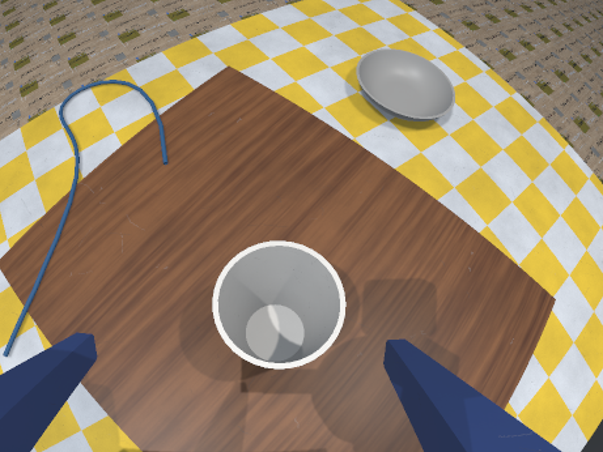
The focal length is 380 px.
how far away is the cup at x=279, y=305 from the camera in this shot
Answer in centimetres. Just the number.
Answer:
28.4
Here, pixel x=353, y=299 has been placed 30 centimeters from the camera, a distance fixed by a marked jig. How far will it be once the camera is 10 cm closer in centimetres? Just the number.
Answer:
20
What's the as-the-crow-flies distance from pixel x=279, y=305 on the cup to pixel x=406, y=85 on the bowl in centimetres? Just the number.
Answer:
29.6
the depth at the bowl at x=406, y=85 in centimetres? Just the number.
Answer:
41.9
